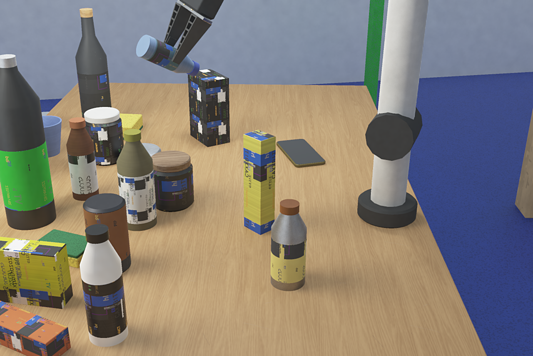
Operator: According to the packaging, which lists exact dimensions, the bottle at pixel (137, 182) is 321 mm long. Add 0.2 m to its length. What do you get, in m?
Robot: 0.521
